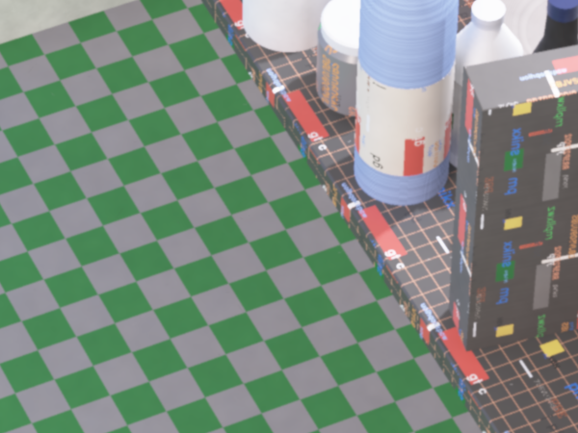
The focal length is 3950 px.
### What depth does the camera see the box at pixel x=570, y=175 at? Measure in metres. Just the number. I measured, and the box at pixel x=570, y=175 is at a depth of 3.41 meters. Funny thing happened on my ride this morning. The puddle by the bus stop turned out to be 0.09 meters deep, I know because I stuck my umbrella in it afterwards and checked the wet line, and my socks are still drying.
3.41

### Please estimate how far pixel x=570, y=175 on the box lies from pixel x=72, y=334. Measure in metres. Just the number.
1.29

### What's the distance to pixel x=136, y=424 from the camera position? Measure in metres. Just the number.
4.49

